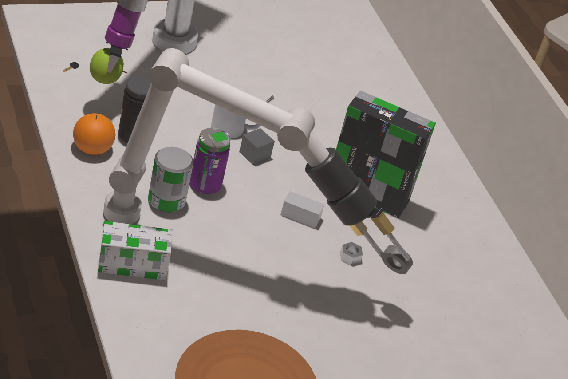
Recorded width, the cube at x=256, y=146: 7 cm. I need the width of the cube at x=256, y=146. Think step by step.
Actual span ≈ 7.0 cm (from the question)
There's nothing to calculate: the width is 7.0 cm.
